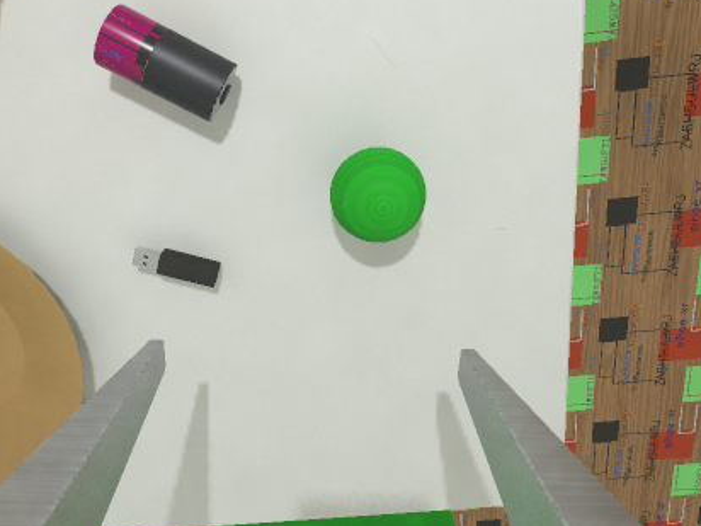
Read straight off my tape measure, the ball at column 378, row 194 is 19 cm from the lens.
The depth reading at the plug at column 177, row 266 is 22 cm.
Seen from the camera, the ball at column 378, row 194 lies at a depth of 19 cm.
